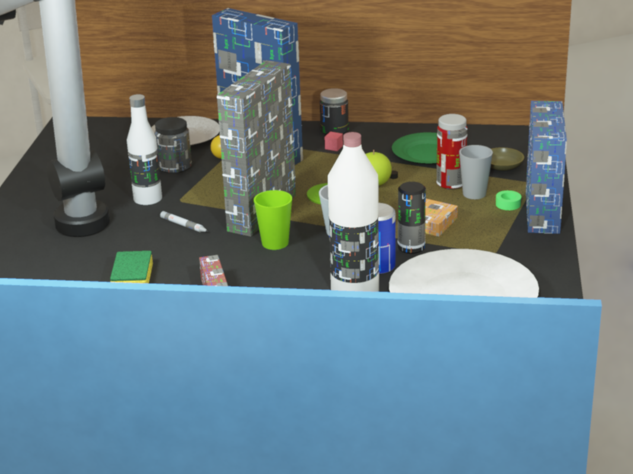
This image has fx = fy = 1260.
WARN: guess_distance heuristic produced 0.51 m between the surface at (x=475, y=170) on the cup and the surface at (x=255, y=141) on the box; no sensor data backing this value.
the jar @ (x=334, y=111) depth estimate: 2.88 m
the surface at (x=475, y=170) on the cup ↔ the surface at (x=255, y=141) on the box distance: 0.47 m
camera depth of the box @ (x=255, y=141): 2.45 m
